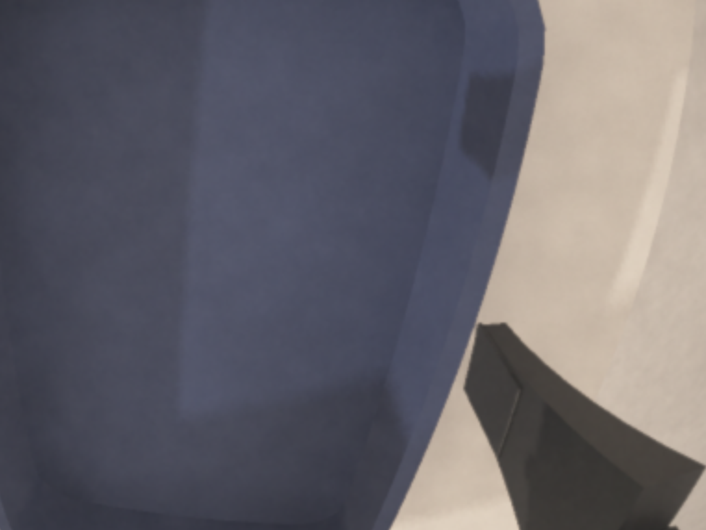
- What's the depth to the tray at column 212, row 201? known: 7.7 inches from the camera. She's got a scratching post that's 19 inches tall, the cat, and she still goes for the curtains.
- 7.7 inches
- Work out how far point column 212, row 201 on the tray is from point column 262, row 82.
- roughly 1.9 inches
